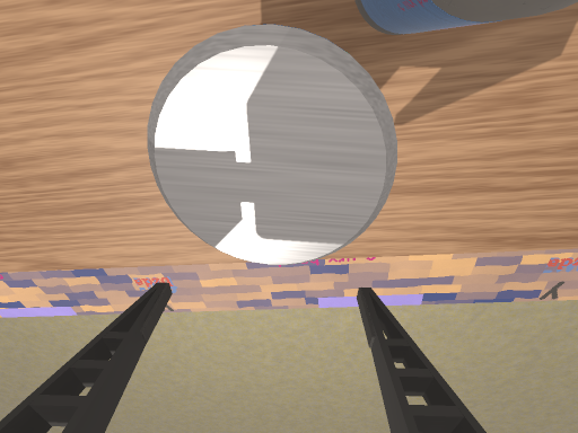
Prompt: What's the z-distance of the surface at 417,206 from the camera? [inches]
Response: ~7.9 inches

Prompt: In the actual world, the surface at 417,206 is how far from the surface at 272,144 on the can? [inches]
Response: ~6.6 inches

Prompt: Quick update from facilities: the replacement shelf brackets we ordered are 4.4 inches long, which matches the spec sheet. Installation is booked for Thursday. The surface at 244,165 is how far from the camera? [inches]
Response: ~2.9 inches

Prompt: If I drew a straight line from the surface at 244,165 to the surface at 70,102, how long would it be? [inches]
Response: ~7 inches

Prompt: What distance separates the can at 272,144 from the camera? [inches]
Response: ~2.8 inches

